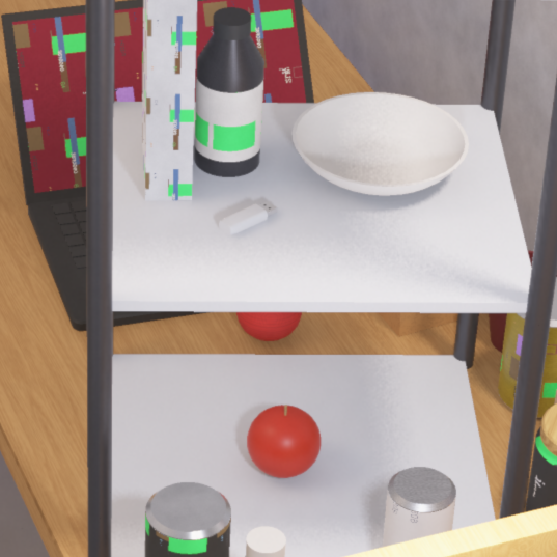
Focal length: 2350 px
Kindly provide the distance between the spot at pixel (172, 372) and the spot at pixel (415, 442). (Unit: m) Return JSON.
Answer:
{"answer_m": 0.2}
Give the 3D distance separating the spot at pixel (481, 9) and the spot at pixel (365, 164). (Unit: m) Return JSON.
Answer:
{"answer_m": 0.8}
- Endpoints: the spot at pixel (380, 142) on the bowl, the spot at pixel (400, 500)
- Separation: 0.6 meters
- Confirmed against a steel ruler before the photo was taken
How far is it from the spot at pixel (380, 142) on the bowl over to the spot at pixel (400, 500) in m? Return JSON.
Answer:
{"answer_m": 0.6}
